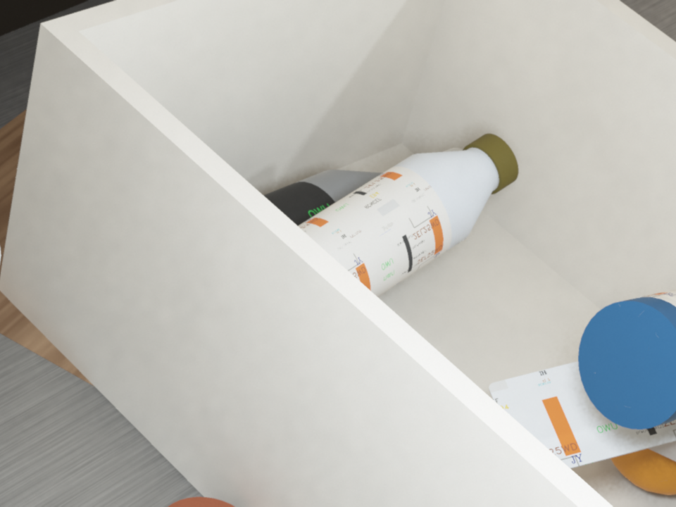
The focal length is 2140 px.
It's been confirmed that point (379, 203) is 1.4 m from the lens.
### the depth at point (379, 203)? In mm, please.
1400 mm, as you mentioned.

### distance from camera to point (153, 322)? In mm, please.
The camera is 1323 mm from point (153, 322).

